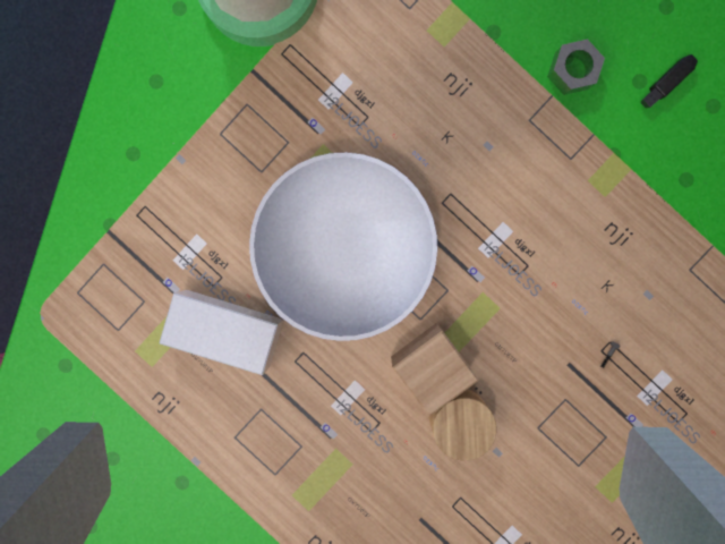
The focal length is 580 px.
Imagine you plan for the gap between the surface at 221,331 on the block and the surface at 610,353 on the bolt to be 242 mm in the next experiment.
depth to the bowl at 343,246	439 mm.
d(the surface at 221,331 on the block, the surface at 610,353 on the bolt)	288 mm.
